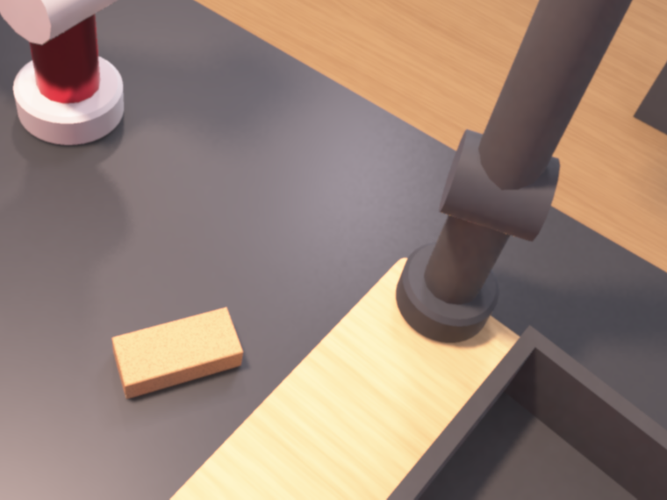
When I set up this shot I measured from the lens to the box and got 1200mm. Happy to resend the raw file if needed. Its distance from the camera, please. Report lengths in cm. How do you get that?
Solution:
Depth ≈ 120.0 cm (as stated)
Answer: 120.0 cm
